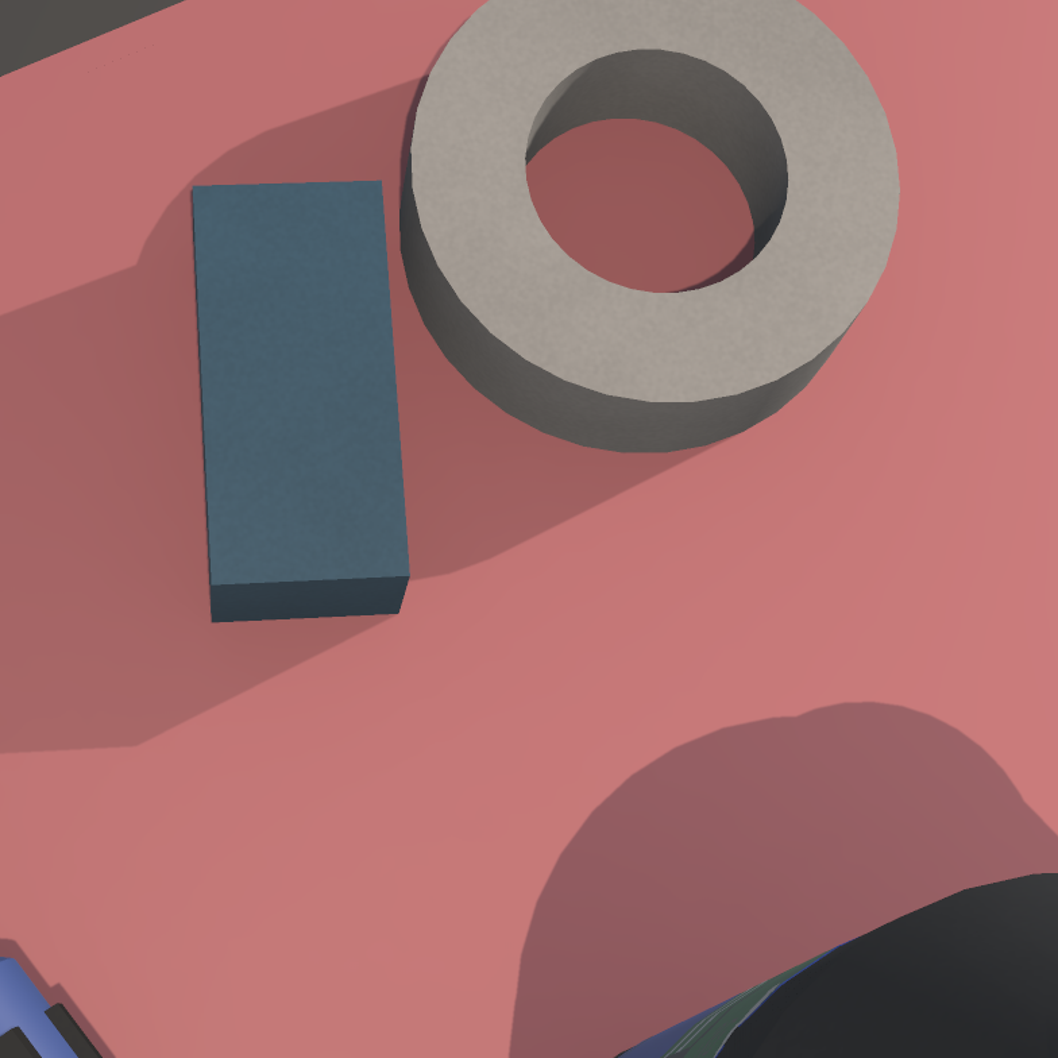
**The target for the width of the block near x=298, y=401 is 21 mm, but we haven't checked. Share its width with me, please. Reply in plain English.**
Close to 22 mm.

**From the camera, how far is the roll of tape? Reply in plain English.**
It's about 303 mm away.

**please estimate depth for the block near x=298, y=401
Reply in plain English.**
About 282 mm from the camera.

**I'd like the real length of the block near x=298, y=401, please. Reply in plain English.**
around 52 mm

